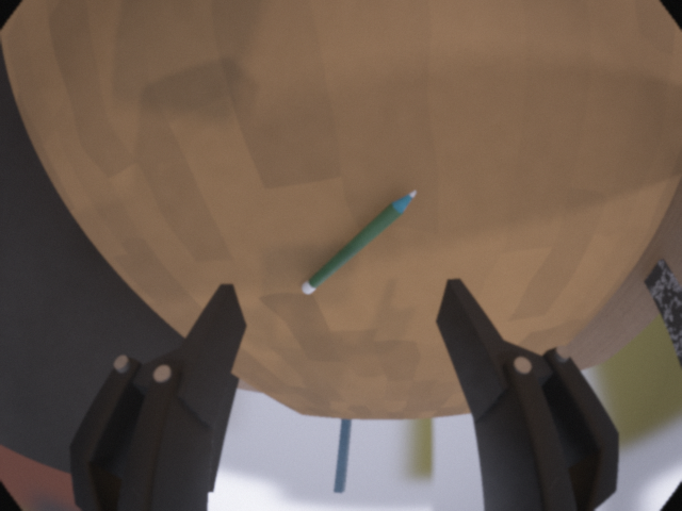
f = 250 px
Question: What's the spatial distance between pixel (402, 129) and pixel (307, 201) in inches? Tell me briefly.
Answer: Close to 2.2 inches.

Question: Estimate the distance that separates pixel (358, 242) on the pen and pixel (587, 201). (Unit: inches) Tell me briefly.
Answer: Around 5.4 inches.

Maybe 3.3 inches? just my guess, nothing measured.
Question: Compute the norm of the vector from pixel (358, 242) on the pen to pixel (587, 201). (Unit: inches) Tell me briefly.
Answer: Roughly 5.4 inches.

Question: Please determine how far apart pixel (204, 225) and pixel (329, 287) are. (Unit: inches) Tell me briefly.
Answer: Looks like 3.5 inches.

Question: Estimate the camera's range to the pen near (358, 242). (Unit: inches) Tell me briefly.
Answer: I'd say 4.9 inches.

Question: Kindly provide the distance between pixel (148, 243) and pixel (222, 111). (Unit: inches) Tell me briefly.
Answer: Just about 5 inches.

